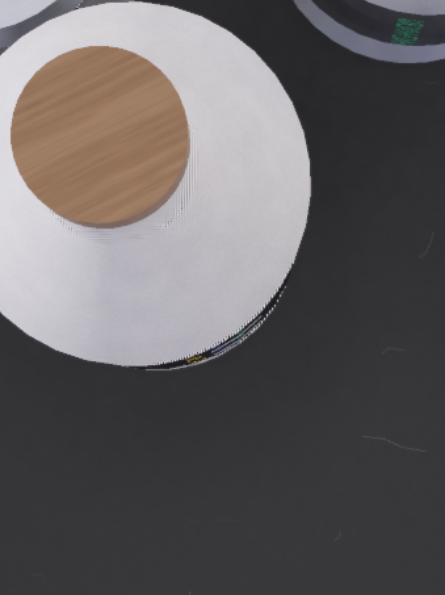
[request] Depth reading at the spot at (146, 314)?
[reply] Roughly 57.2cm
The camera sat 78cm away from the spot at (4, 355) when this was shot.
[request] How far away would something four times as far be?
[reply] 312cm
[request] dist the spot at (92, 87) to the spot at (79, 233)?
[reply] Roughly 5.4cm
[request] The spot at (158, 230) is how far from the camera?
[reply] Roughly 53.3cm
